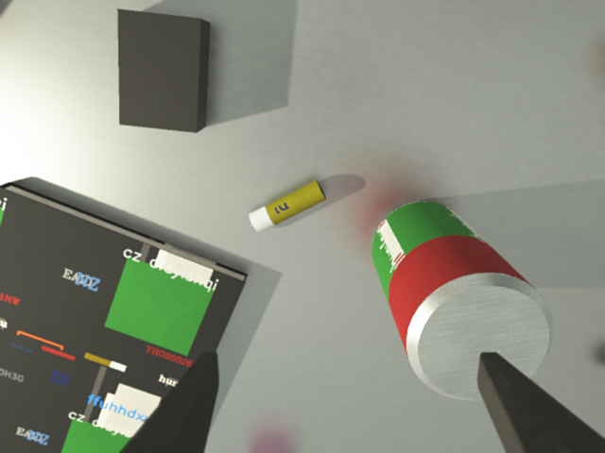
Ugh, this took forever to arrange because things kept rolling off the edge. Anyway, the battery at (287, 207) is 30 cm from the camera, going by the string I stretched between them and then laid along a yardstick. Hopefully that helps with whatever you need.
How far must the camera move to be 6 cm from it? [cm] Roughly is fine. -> 24 cm.
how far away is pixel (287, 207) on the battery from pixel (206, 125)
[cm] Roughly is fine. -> Approx. 7 cm.
